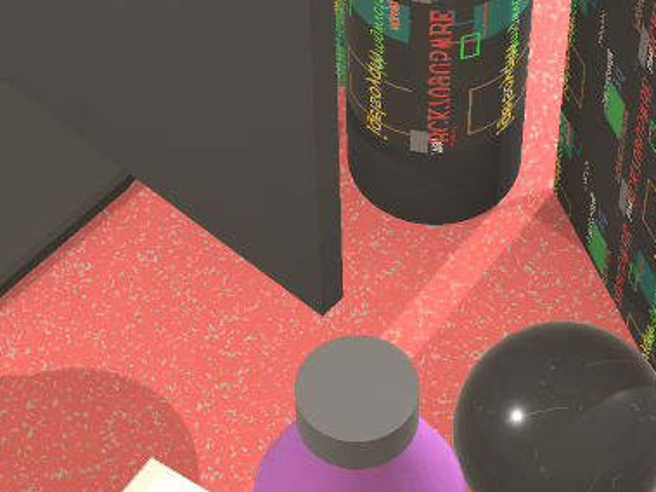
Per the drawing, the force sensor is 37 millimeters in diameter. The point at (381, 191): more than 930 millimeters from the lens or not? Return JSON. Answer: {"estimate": false}
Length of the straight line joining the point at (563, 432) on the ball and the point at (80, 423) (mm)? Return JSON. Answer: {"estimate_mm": 166}
